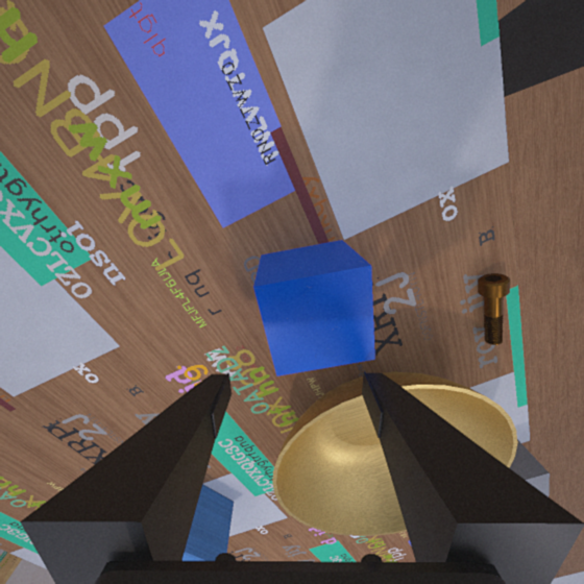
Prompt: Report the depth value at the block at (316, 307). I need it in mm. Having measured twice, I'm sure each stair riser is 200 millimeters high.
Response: 123 millimeters

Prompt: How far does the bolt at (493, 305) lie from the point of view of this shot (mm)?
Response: 181 millimeters

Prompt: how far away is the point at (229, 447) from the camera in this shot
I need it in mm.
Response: 253 millimeters

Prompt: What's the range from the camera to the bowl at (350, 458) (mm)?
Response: 258 millimeters

